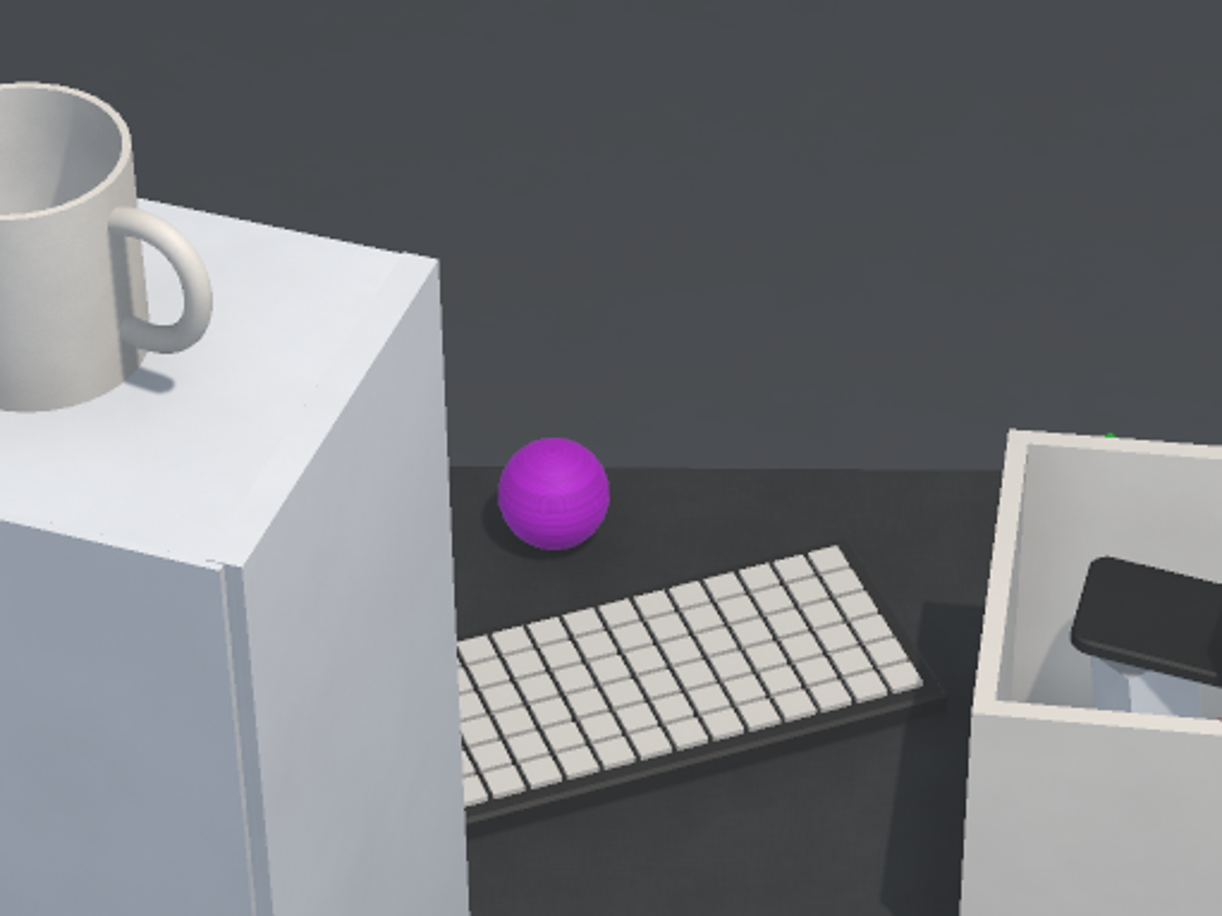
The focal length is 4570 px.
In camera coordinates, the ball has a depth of 2.32 m.
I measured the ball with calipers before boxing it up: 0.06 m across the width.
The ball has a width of 0.06 m.
